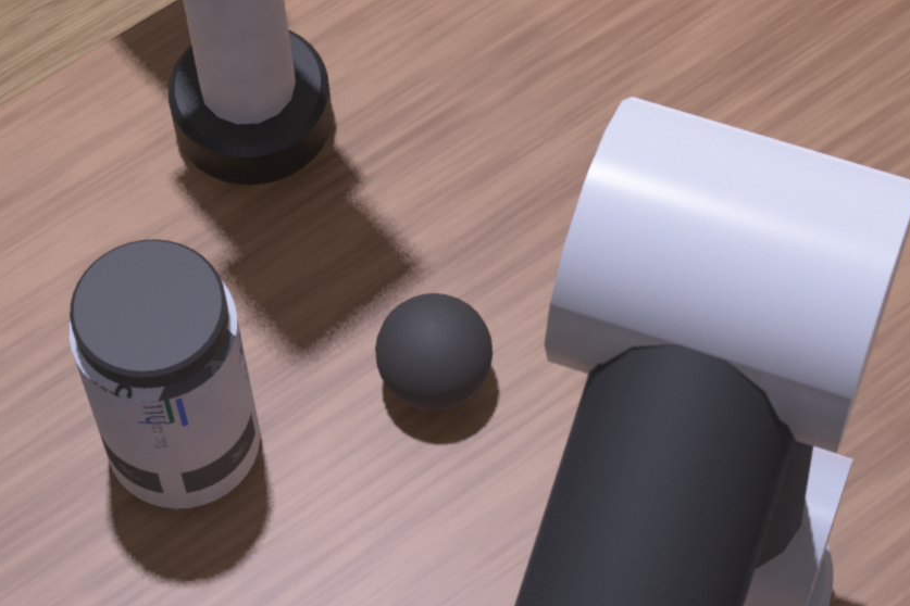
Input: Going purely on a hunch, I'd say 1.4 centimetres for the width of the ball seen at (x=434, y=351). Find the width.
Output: 5.5 centimetres
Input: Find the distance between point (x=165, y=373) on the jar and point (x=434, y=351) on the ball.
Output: 15.3 centimetres
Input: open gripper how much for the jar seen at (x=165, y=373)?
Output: 7.2 centimetres
